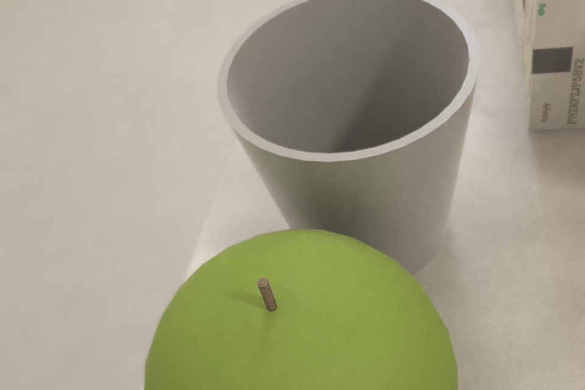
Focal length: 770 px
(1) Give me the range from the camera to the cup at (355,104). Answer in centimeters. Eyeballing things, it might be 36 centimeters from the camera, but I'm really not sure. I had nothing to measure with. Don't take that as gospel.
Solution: 27.8 centimeters
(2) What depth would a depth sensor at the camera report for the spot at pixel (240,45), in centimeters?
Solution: 24.1 centimeters
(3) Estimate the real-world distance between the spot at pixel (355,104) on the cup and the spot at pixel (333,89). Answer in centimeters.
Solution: 1.1 centimeters
